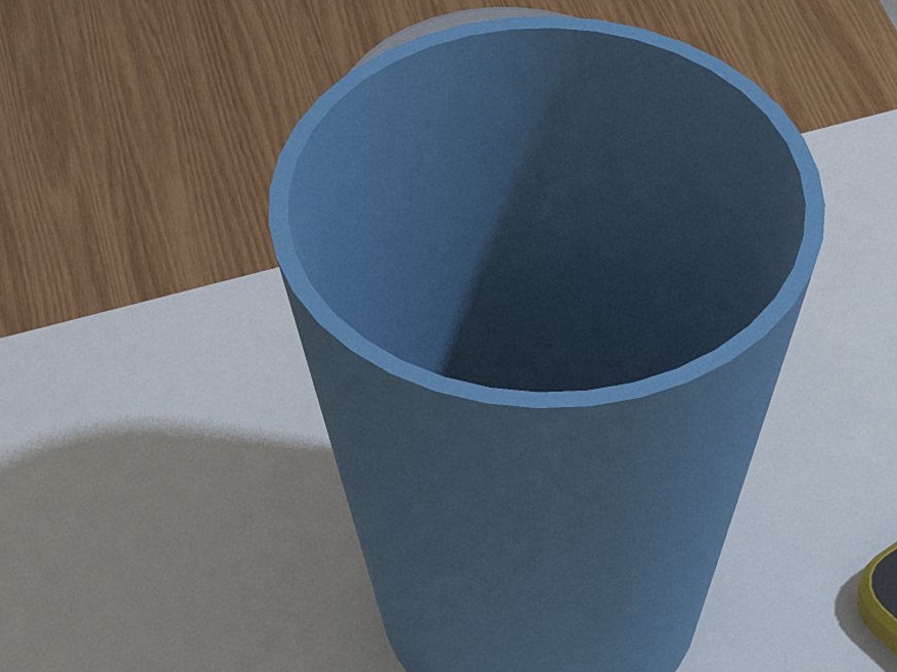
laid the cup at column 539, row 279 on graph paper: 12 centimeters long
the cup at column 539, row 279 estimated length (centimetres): 12
